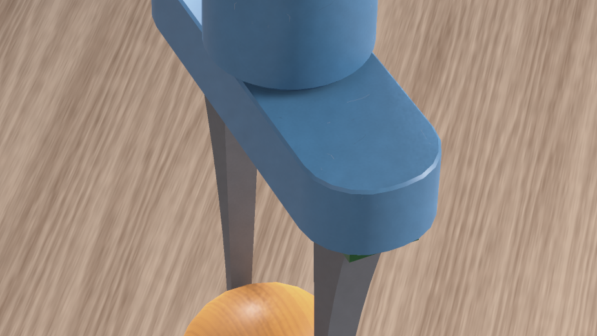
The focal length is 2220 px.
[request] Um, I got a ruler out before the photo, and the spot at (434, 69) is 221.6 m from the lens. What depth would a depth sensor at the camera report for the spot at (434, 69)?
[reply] It looks closer to 221.6 centimetres, so I'd double-check that 221.6 m.
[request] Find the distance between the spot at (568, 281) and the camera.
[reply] around 198.6 centimetres
